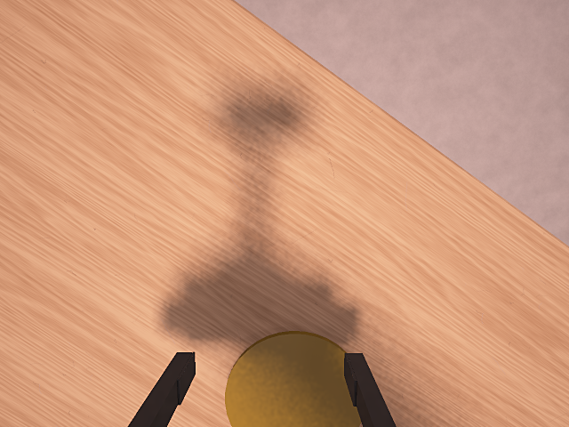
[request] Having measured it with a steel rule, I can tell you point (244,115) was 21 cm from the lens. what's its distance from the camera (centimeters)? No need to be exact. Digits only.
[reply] 21
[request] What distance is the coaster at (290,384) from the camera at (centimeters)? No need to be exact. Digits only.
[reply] 23
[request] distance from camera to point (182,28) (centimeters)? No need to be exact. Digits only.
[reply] 20
